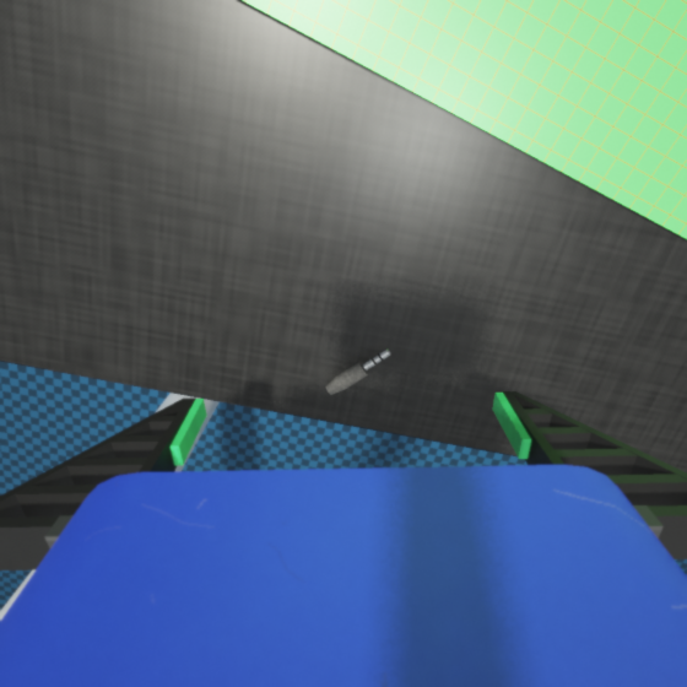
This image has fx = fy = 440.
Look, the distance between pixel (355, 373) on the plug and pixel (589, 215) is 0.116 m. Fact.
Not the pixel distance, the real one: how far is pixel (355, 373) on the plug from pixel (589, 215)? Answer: 0.116 m
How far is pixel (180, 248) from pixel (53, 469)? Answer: 0.105 m
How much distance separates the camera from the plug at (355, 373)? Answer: 0.196 m
